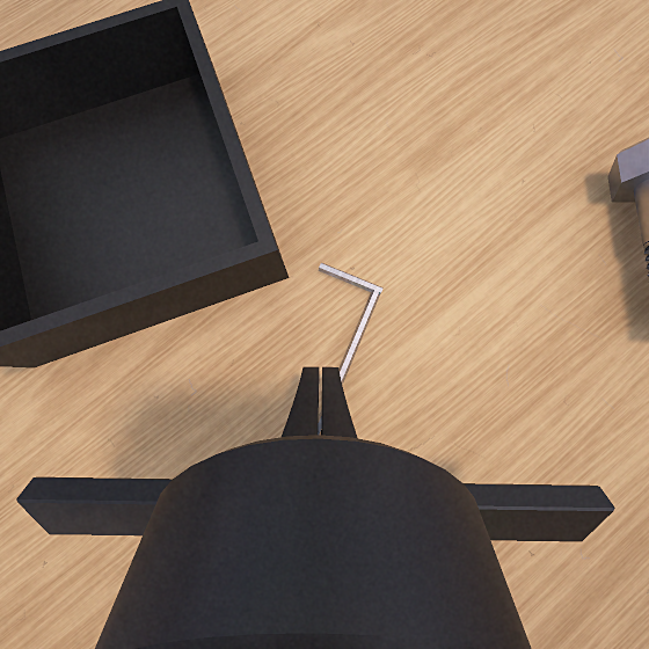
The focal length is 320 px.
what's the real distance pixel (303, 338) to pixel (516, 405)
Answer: About 95 millimeters.
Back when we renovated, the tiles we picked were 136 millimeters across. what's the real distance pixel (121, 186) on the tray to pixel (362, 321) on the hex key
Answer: About 132 millimeters.
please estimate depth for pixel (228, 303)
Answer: About 148 millimeters.
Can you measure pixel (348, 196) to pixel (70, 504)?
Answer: About 148 millimeters.
